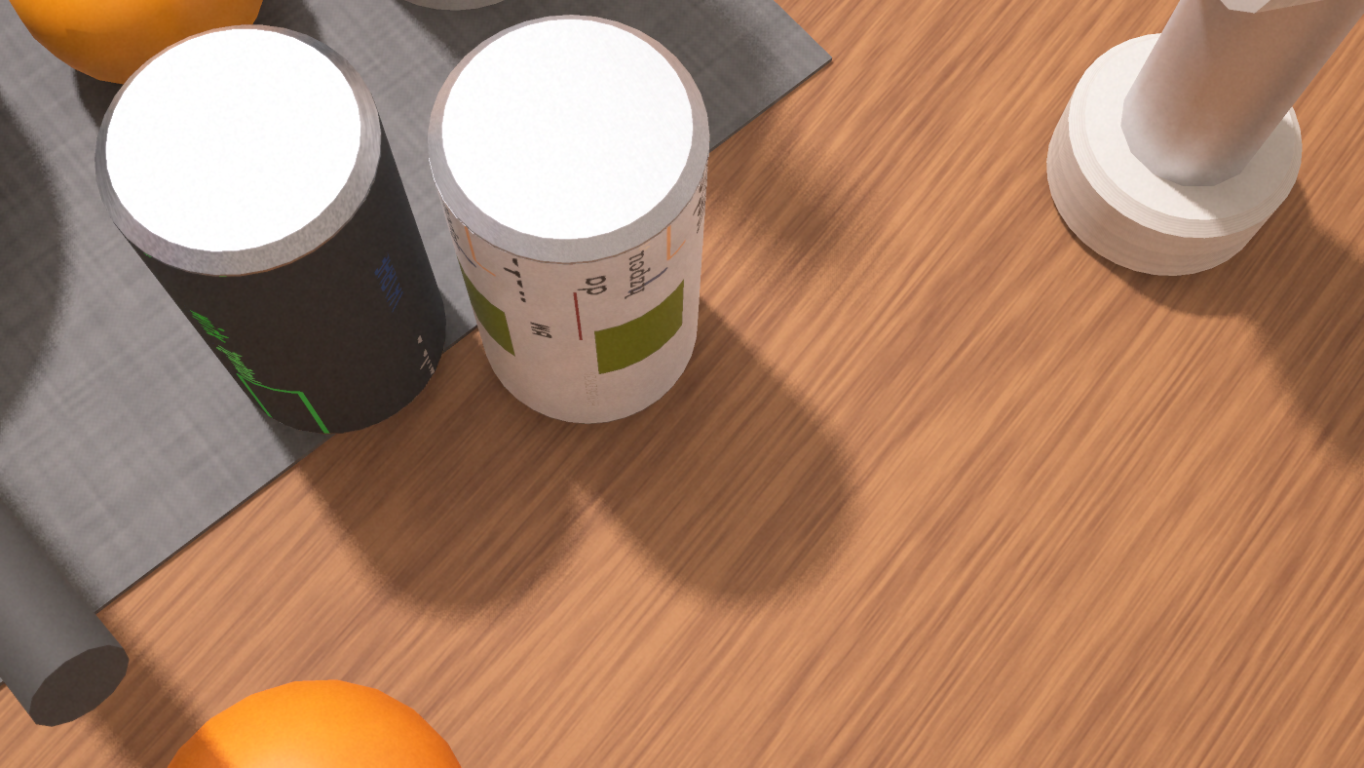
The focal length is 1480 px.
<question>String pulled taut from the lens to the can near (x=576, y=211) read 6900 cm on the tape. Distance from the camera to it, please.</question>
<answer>I think there's been a mix-up: it looks like 33.4 cm, not 6900 cm.</answer>
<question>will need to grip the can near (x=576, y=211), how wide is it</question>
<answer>6.5 cm</answer>
